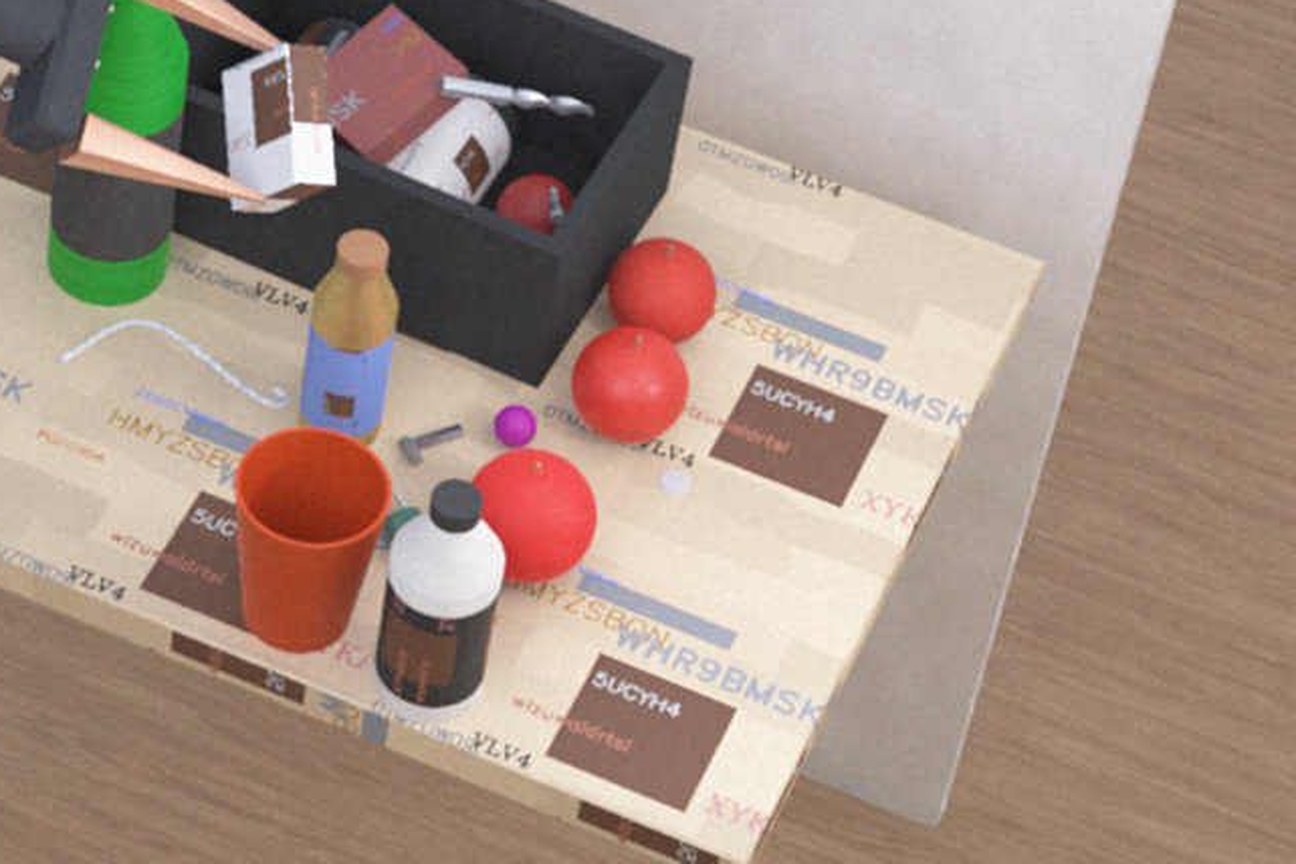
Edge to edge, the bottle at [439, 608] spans 0.06 meters.
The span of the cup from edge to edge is 0.08 meters.
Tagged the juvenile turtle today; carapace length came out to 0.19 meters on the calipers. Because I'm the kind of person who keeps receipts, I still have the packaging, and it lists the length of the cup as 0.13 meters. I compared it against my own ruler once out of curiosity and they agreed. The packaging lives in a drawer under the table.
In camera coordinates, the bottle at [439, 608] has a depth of 2.93 meters.
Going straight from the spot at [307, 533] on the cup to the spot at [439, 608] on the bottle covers 0.15 meters.
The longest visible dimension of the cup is 0.13 meters.
